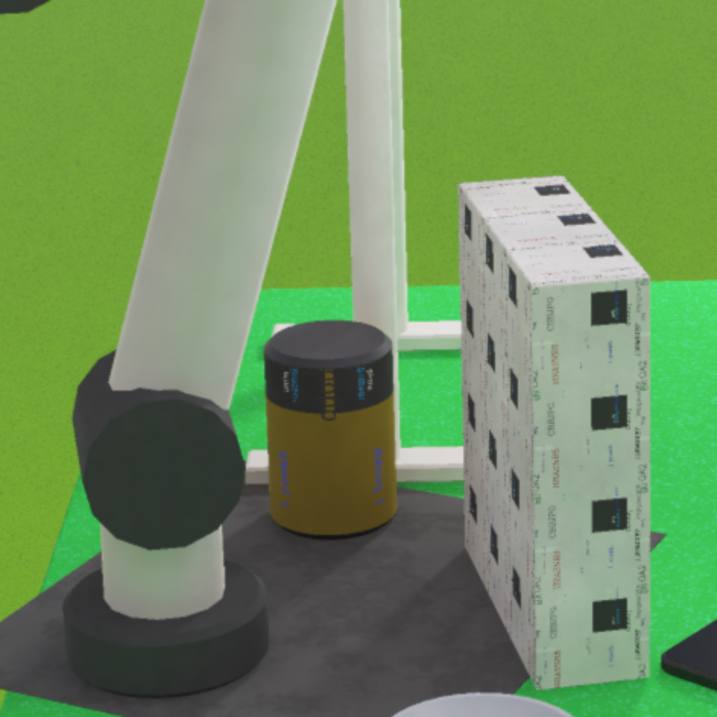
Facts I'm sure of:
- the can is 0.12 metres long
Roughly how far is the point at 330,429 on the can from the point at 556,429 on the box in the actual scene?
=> I get 0.22 metres.
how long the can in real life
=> You said it's 0.12 metres.
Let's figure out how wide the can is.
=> 0.07 metres wide.
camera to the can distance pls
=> 1.45 metres from the camera.
